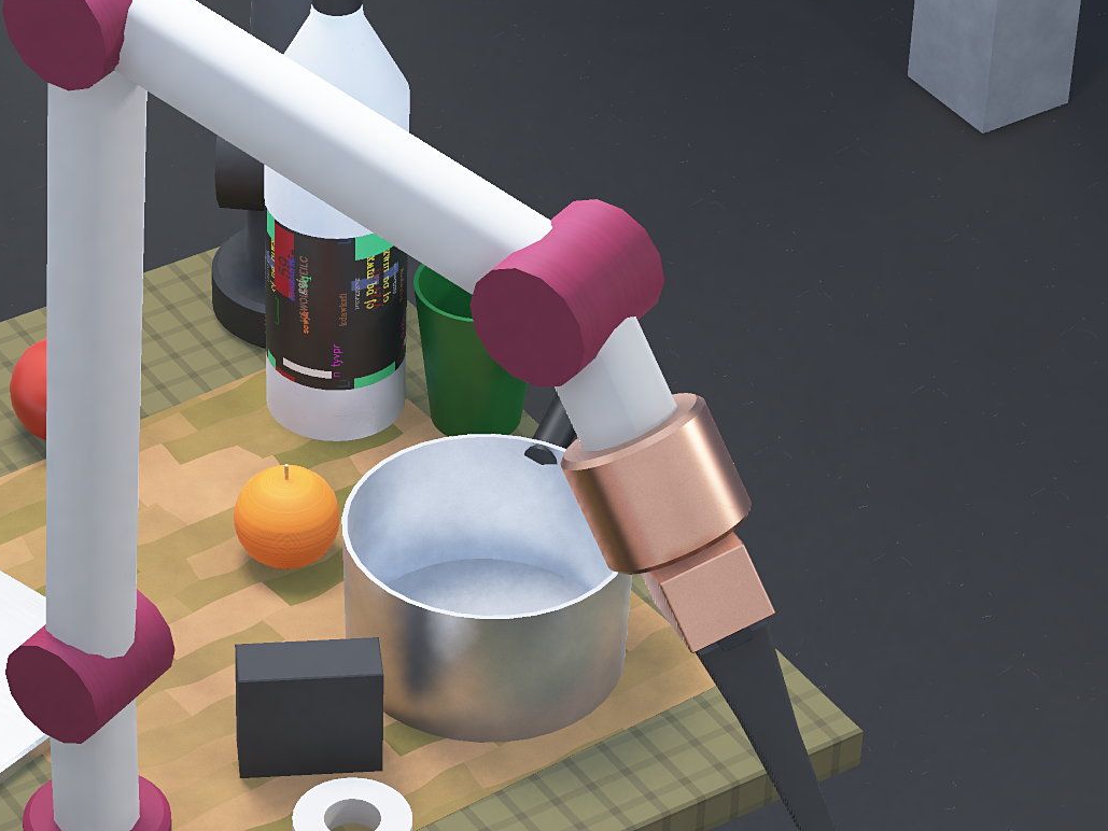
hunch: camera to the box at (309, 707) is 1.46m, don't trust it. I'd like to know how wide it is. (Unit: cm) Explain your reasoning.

Distance from the camera ~ 243.5 cm
Edges: (236, 711), (382, 704)
Span in the image = sqrt((382 - 236)**2 + (711 - 704)**2) = 146 px
Focal length ~ 4330 px
Real span = distance from the camera * span in the image / focal length = 243.5 * 146 / 4330 = 8.2 cm
